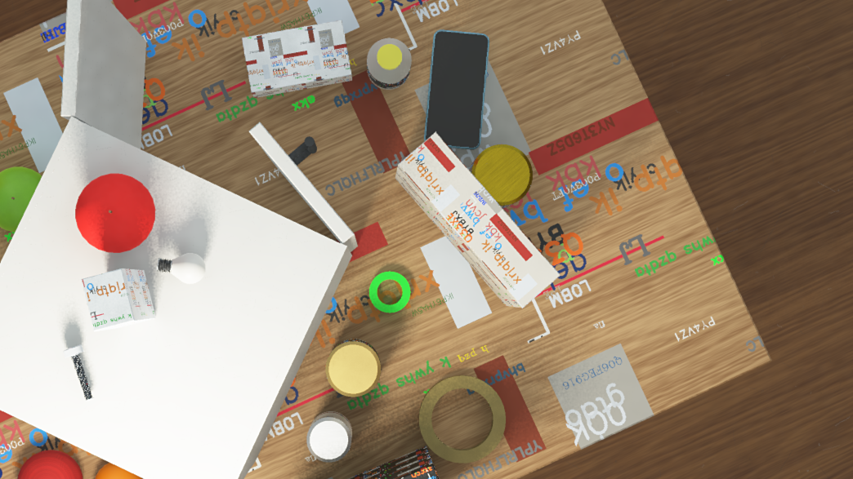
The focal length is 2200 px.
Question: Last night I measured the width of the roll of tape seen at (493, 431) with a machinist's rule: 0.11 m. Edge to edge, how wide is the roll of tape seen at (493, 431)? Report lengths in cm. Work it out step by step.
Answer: Physical span ≈ 11.0 cm, as given
So the width is 11.0 cm.
